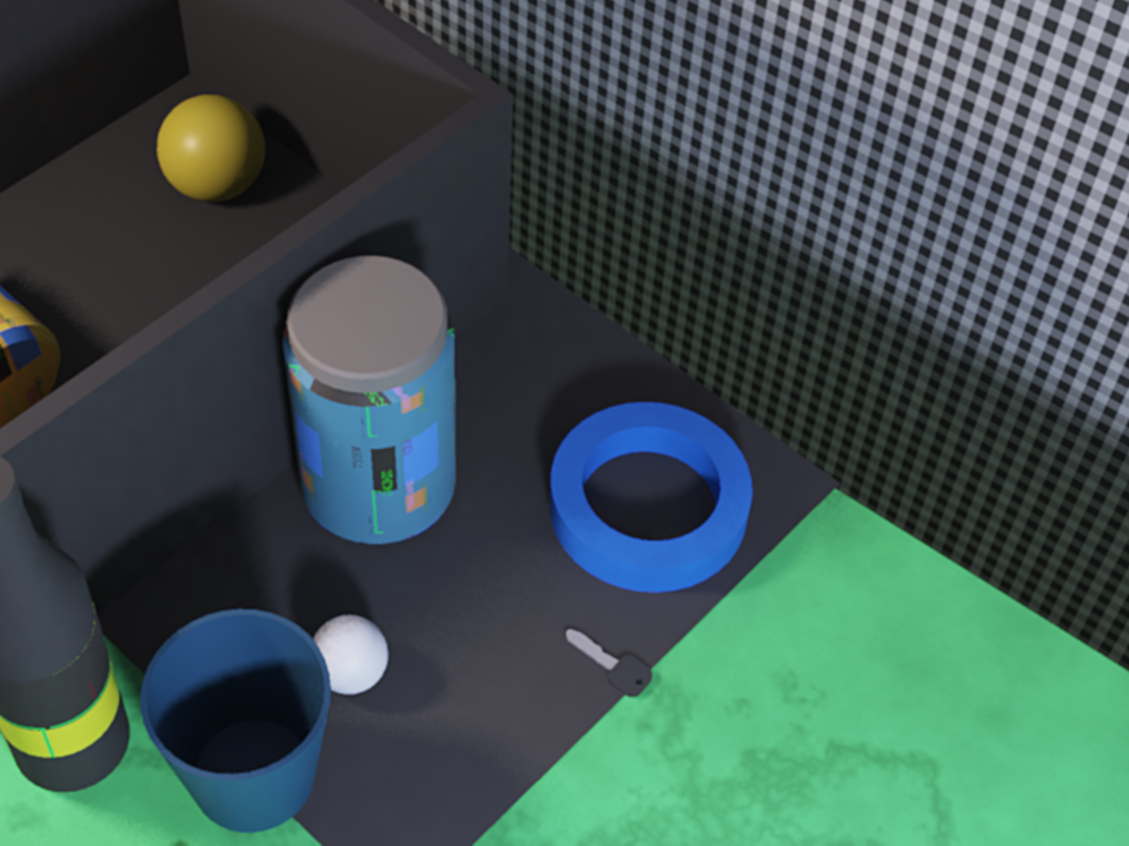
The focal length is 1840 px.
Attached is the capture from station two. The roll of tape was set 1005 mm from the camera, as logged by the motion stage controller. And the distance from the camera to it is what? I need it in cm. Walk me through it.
Distance ≈ 100.5 cm (given)
There's nothing to calculate: the depth is 100.5 cm.
